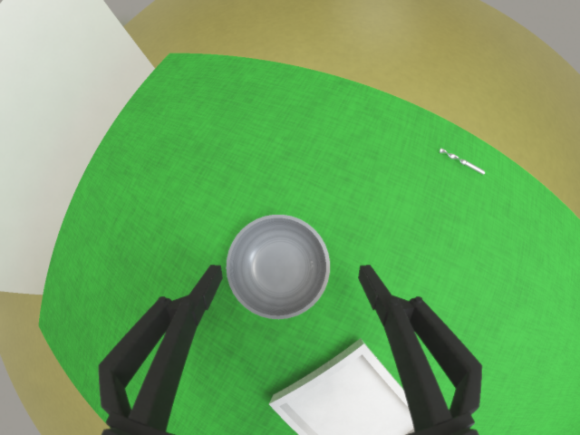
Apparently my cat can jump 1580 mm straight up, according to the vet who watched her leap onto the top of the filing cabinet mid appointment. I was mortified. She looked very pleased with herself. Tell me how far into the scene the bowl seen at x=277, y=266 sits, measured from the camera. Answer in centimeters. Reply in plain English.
The camera is 20.9 centimetres from the bowl seen at x=277, y=266.
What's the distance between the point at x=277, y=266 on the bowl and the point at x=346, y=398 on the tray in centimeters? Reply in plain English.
Roughly 14.6 centimetres.
